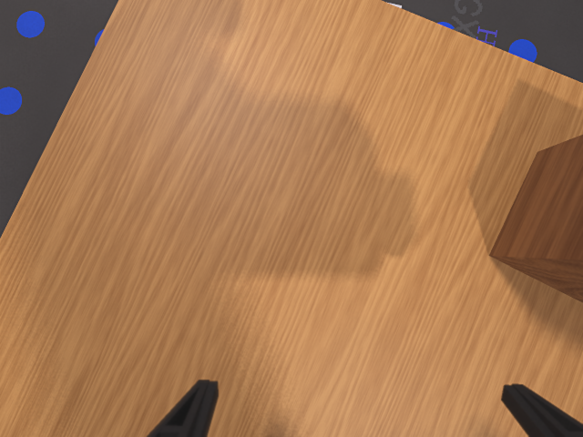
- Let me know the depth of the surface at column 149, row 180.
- roughly 167 millimeters
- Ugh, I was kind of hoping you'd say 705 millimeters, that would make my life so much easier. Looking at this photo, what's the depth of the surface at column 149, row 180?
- roughly 167 millimeters
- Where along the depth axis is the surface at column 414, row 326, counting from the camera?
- roughly 162 millimeters
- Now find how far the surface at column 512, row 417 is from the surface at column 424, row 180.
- roughly 112 millimeters
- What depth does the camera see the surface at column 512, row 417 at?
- roughly 159 millimeters
